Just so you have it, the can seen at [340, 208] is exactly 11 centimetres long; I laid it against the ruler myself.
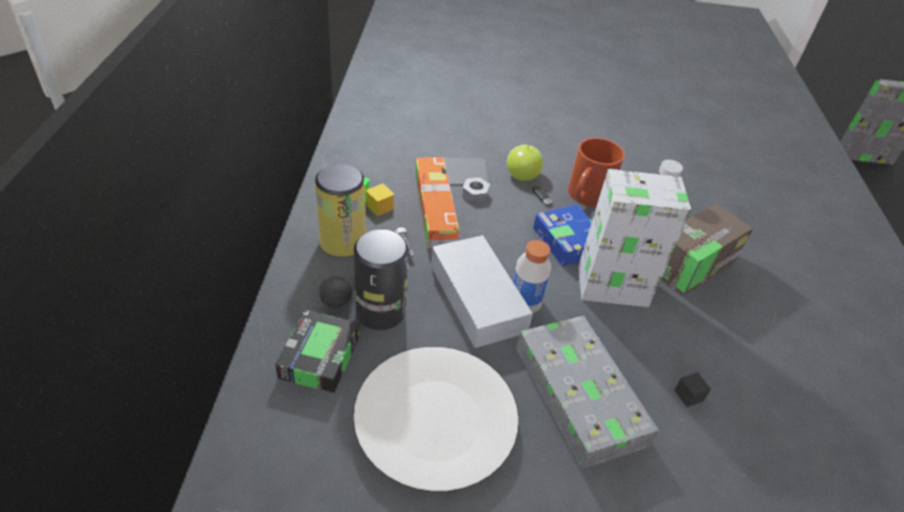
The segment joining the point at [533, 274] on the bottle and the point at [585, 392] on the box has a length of 14 centimetres.
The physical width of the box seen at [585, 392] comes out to 8 centimetres.
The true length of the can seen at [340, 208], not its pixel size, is 11 centimetres.
